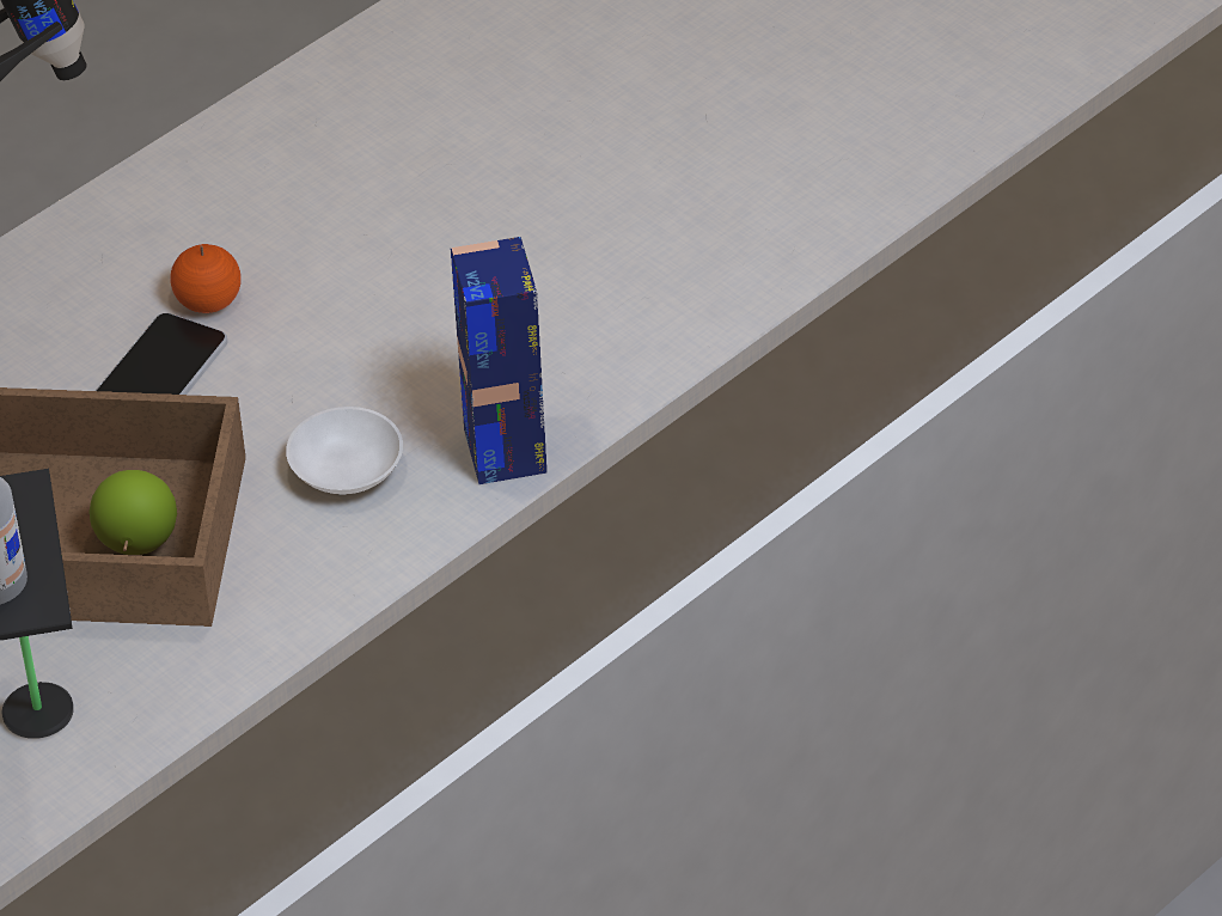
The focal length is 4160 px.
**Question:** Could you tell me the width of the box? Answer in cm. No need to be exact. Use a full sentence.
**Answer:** Edge to edge, the box spans 7 cm.

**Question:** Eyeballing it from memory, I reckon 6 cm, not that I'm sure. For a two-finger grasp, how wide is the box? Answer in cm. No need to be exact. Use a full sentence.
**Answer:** For the box, the width is 7 cm.

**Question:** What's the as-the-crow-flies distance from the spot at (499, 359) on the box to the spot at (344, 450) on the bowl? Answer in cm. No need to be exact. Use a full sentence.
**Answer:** The segment joining the spot at (499, 359) on the box and the spot at (344, 450) on the bowl has a length of 21 cm.

